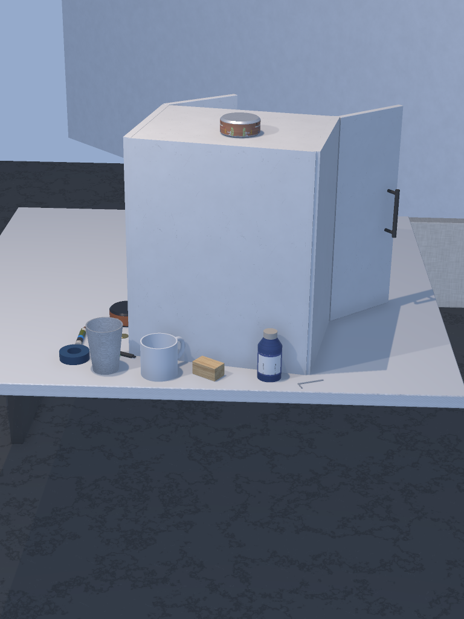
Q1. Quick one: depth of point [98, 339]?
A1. 7.8 ft

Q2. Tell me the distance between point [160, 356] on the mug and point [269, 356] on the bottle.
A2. 0.8 ft

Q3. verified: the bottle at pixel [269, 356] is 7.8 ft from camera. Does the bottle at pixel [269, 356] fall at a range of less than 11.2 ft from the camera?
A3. Yes

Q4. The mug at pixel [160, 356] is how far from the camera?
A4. 7.8 ft

